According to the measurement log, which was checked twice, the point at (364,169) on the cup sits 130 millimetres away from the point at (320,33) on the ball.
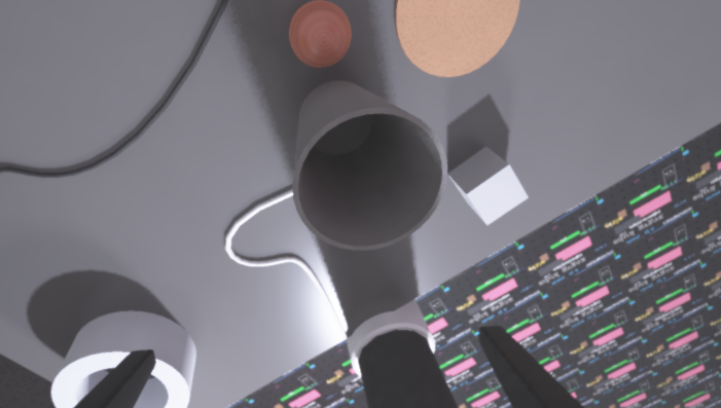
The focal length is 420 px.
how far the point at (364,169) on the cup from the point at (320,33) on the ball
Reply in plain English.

The stated value is 130 millimetres.

